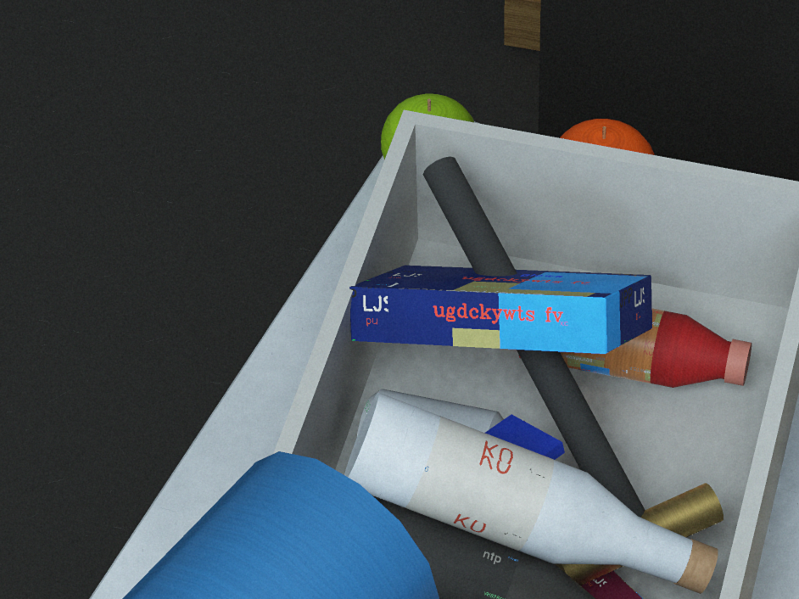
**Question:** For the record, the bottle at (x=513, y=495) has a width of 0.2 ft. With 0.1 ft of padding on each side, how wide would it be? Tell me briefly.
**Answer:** It works out to 0.4 ft.

